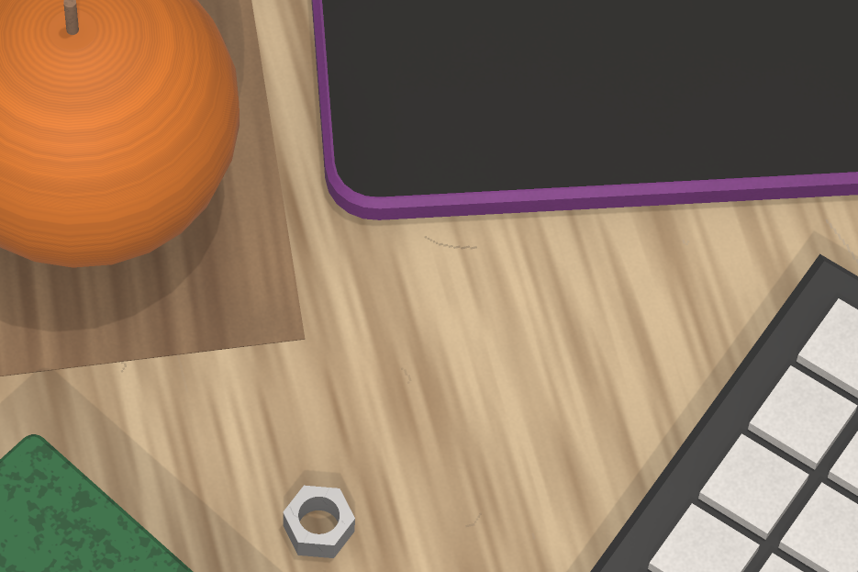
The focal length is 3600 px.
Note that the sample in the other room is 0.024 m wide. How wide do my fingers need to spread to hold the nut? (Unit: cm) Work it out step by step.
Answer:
Distance ≈ 73.3 cm
Opposite edges: (283, 518), (354, 524)
Size in the image = √((354 - 283)² + (524 - 518)²) = 71 px
True size = distance · size in the image / focal length = 73.3 · 71 / 3600 = 1.4 cm
